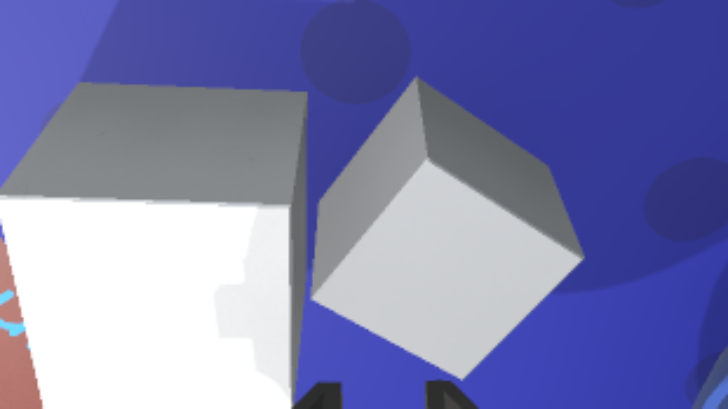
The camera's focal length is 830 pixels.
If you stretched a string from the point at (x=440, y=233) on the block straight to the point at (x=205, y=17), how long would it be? 6 centimeters
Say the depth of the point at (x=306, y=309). 20 centimeters
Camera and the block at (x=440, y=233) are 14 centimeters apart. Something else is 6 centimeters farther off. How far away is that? 20 centimeters
